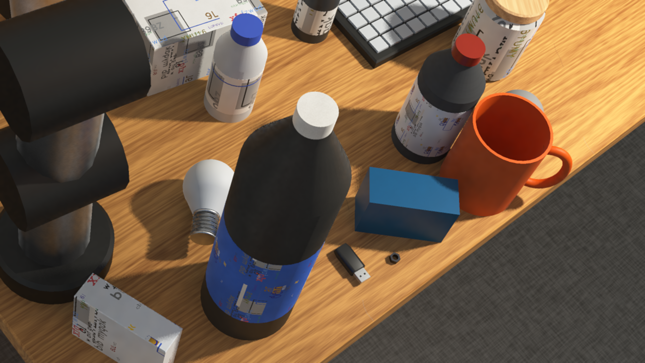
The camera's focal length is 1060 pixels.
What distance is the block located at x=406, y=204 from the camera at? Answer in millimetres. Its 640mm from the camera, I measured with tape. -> According to the information above, 640mm.
